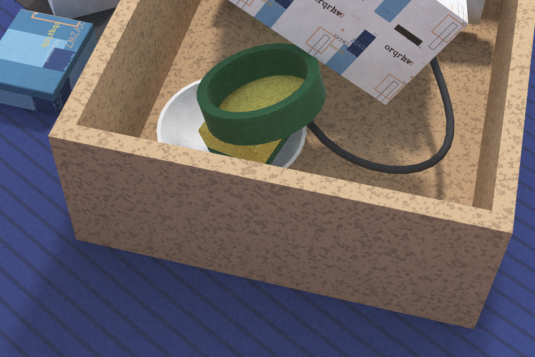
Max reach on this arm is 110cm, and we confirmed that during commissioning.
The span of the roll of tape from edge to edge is 8.8cm.
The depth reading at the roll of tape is 62.2cm.
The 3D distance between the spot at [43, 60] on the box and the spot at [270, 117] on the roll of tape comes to 24.3cm.
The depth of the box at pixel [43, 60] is 76.3cm.
